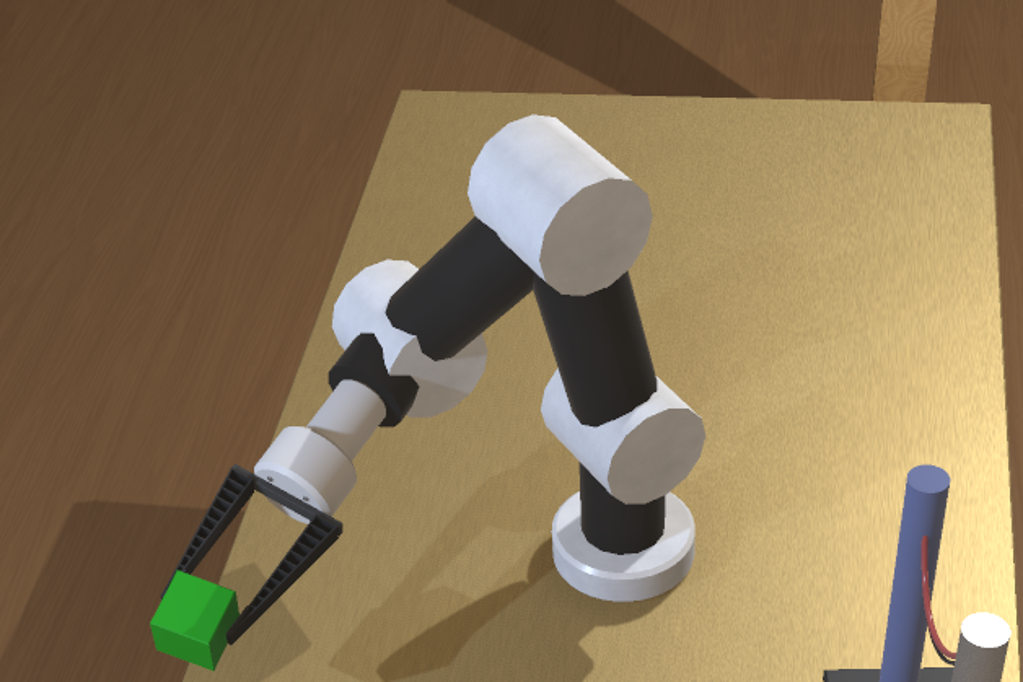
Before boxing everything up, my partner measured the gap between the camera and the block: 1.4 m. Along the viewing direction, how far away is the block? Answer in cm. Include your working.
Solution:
Depth ~ 140.0 cm, as given
No estimate is needed, so the answer is 140.0 cm.
